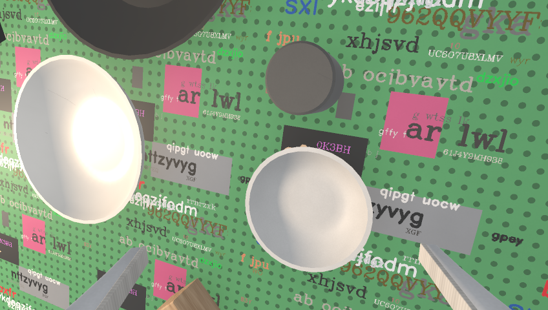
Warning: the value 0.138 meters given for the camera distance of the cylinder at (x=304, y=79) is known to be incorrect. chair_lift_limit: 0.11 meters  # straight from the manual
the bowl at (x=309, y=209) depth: 0.226 meters.
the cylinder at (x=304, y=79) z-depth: 0.176 meters.
